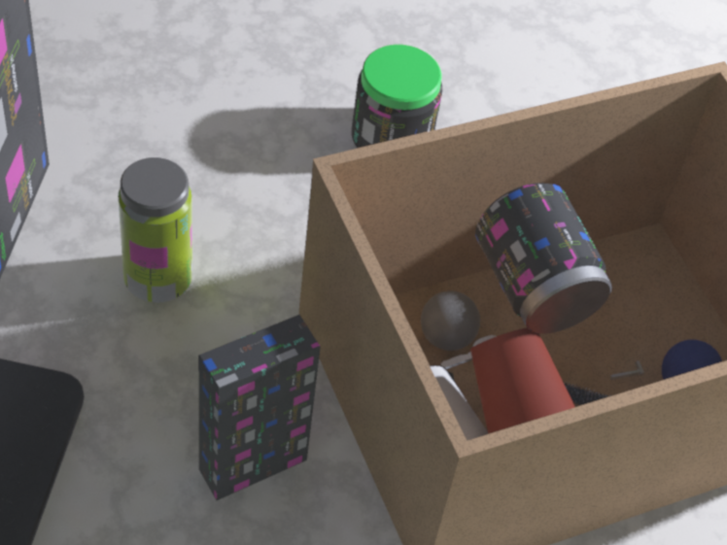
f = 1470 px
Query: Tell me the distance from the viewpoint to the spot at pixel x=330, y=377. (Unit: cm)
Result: 134.1
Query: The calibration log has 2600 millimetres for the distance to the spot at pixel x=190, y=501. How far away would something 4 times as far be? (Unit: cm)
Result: 1040
